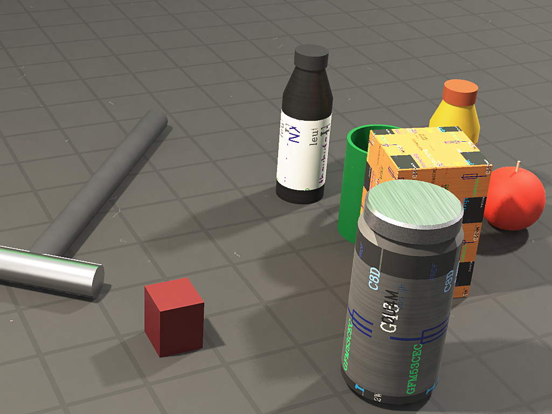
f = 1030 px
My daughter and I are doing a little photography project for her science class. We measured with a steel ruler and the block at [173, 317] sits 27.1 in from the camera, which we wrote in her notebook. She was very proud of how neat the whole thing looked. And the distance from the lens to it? 27.1 in.
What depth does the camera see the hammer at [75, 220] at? The depth is 31.9 in.
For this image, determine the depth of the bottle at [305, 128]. It's 33.9 in away.
